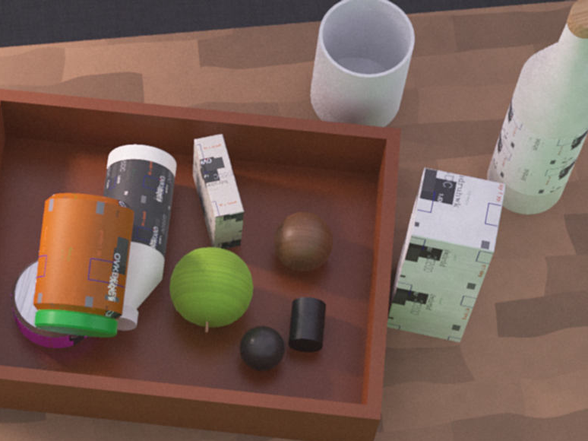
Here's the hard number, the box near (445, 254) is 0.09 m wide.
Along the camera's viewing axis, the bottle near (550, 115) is 2.02 m out.
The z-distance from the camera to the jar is 2.02 m.
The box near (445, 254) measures 0.09 m across.
